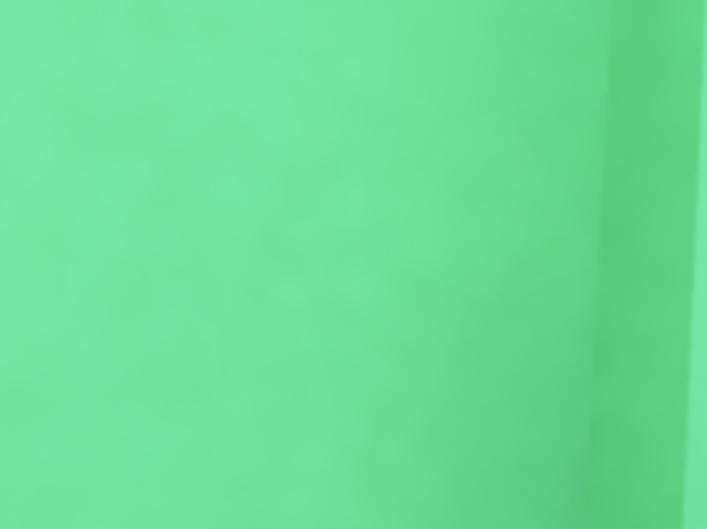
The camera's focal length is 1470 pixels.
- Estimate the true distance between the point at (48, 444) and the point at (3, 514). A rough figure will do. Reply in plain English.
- 1 cm
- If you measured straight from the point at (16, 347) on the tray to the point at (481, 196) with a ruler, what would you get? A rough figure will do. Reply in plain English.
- roughly 7 cm
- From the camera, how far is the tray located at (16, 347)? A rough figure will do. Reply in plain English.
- It's roughly 21 cm from the lens.
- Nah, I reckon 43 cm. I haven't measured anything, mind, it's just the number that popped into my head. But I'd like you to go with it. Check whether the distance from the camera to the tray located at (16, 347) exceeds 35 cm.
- no
